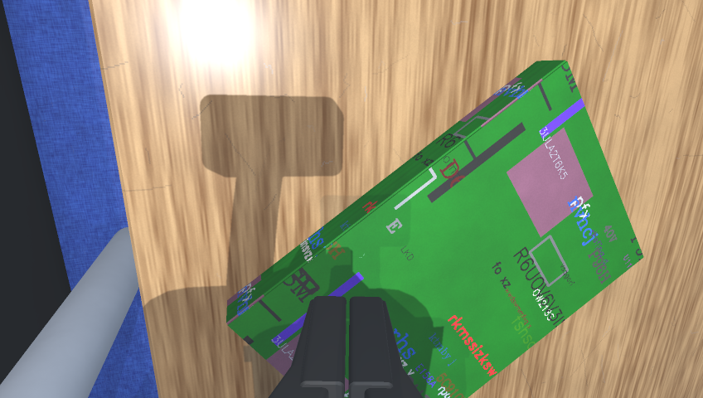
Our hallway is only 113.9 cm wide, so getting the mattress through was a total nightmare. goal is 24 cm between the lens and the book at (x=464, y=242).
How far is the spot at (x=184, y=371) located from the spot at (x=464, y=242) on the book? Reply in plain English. As the crow flies, the spot at (x=464, y=242) on the book to the spot at (x=184, y=371) is 17.9 cm.
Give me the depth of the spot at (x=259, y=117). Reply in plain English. Measured from the camera, the spot at (x=259, y=117) is 20 cm away.
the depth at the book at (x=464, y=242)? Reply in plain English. The book at (x=464, y=242) sits 22.7 cm from the camera.
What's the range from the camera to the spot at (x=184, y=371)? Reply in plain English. The distance between the lens and the spot at (x=184, y=371) is 23.1 cm.
